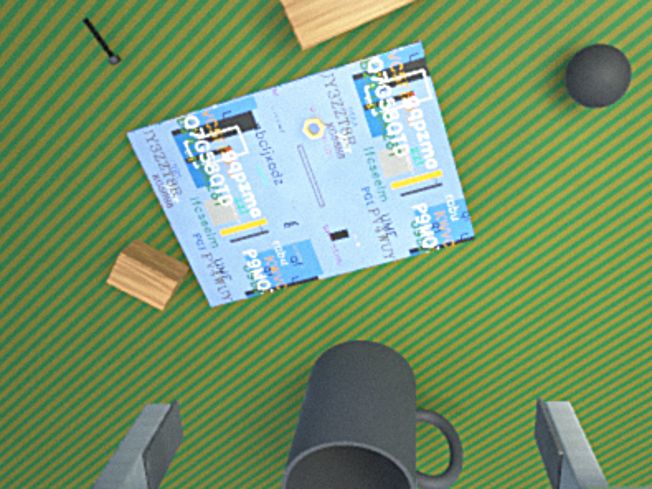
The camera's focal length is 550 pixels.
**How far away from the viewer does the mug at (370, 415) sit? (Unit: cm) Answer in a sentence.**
It's roughly 39 cm from the lens.

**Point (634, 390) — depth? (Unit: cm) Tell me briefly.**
44 cm from the camera.

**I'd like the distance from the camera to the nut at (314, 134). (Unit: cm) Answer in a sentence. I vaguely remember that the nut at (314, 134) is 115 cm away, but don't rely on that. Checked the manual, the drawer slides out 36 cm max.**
I'd estimate 37 cm.

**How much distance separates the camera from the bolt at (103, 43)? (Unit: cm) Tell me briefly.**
Around 38 cm.

